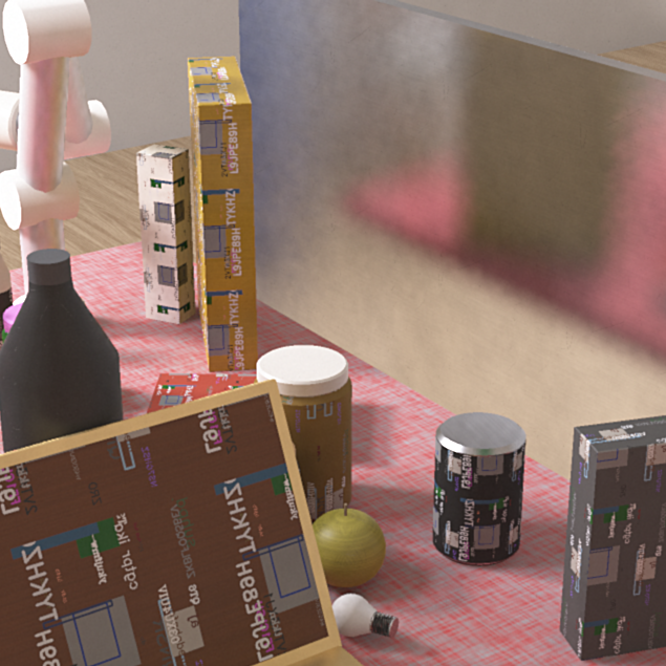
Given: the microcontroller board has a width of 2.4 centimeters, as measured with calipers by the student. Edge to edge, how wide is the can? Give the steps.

Distance ≈ 126.2 cm
Endpoints: (434, 487), (523, 490)
Span in the image = √((523 - 434)² + (490 - 487)²) = 89 px
Focal length ≈ 1540 px
Actual span = distance × span in the image / focal length = 126.2 × 89 / 1540 = 7.3 cm
